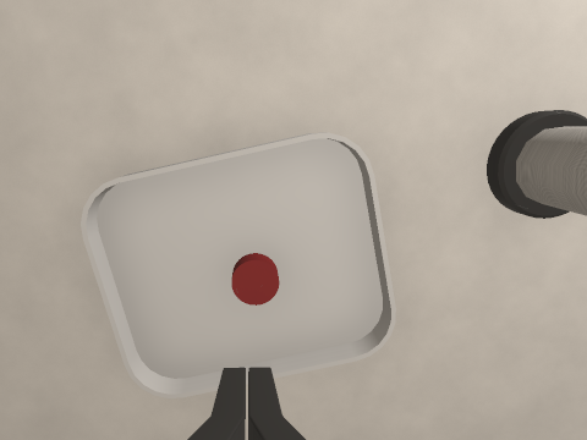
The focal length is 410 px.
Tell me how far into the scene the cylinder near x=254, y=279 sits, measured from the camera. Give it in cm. 34.9
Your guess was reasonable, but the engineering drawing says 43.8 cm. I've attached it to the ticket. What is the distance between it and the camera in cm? 43.8
